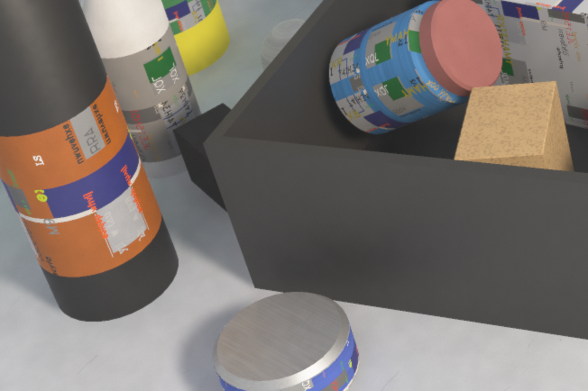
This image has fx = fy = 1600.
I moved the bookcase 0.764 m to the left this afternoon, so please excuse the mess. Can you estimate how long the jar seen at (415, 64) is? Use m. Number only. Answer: 0.118
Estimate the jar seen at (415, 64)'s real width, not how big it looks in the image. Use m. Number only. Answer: 0.069
